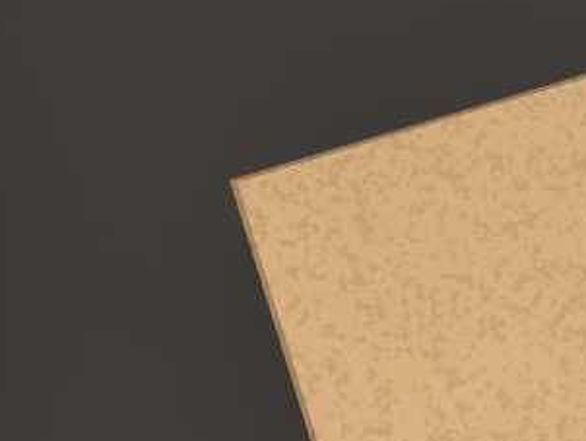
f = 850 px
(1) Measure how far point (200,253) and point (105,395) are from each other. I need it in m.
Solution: 0.028 m
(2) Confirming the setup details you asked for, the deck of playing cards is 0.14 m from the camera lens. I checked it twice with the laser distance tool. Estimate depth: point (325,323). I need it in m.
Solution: 0.111 m
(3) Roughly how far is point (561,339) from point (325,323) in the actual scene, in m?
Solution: 0.032 m
